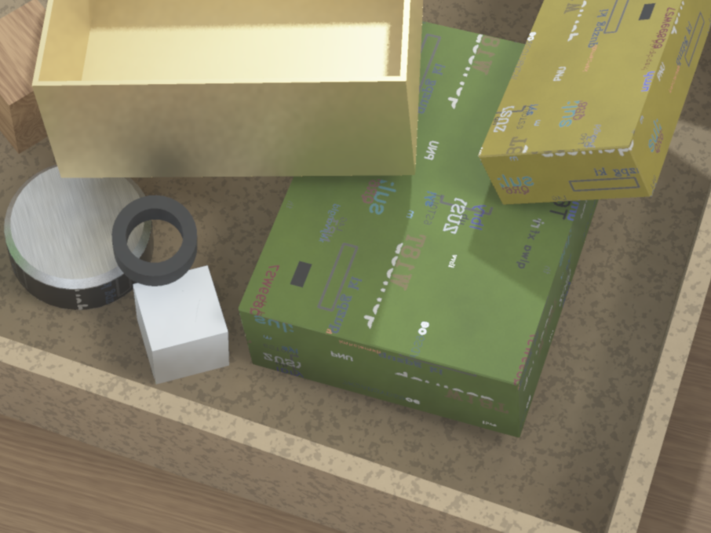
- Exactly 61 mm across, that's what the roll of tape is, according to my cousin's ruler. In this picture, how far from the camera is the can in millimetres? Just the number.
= 1571
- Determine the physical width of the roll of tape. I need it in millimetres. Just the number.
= 61
